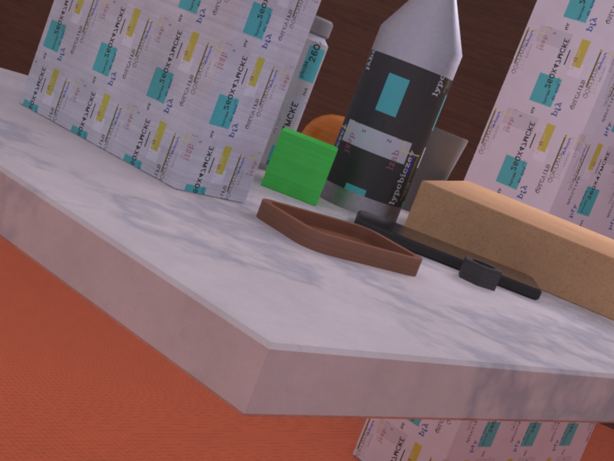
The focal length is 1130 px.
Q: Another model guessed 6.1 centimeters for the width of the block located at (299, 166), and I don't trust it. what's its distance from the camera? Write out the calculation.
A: Actual size ~ 4.4 cm
Edges: (272, 155), (327, 177)
Size in the image = sqrt((327 - 272)**2 + (177 - 155)**2) = 59 px
Distance = focal length * actual size / size in the image = 1130 * 4.4 / 59 = 84.3 cm
